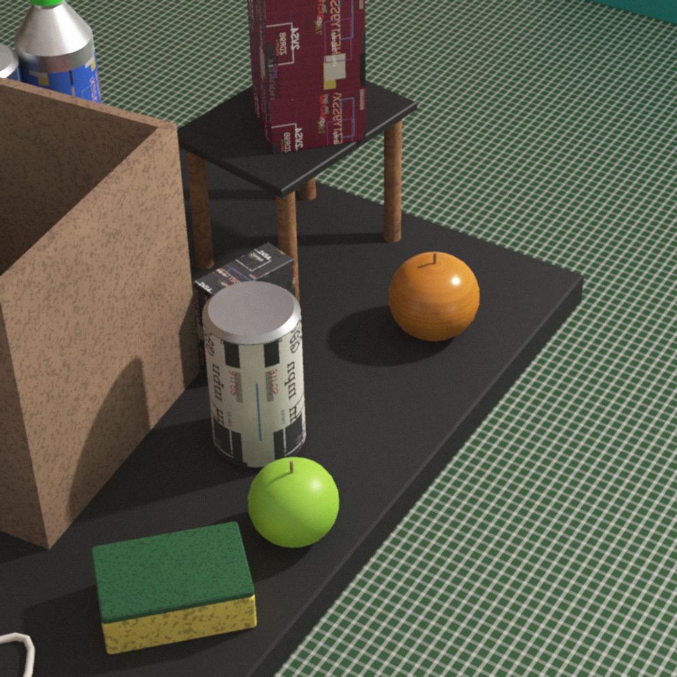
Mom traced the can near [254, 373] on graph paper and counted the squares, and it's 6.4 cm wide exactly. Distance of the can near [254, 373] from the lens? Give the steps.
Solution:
True size = 6.4 cm, as given
Opposite edges: (208, 376), (303, 372)
Size in the image = √((303 - 208)² + (376 - 372)²) = 95 px
Focal length ≈ 1600 px
Distance = focal length × true size / size in the image = 1600 × 6.4 / 95 = 107.8 cm
